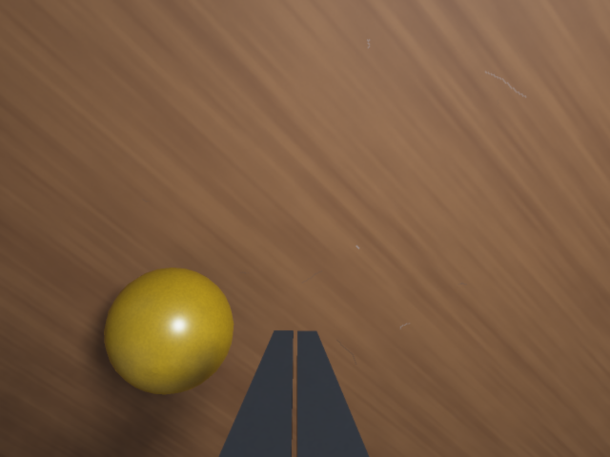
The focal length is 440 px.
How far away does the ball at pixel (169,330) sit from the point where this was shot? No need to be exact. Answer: In camera coordinates, the ball at pixel (169,330) has a depth of 13 cm.
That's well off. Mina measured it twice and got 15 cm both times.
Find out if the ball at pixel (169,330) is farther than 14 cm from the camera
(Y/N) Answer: Y.
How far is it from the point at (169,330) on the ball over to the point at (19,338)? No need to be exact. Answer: The point at (169,330) on the ball and the point at (19,338) are 10 cm apart.
